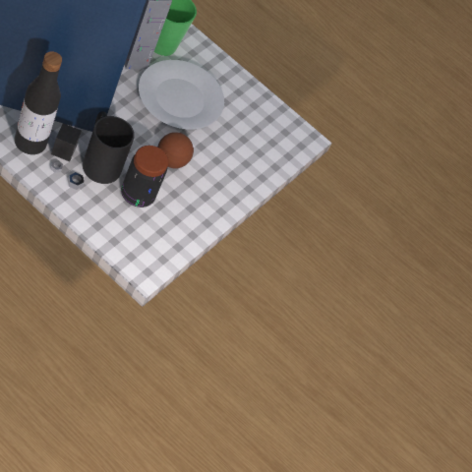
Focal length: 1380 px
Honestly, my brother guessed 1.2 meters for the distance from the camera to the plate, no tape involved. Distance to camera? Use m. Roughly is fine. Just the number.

2.6

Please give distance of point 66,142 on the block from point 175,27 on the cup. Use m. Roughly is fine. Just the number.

0.3

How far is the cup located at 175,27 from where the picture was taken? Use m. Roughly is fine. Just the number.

2.6

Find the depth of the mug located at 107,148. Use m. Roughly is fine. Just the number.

2.4

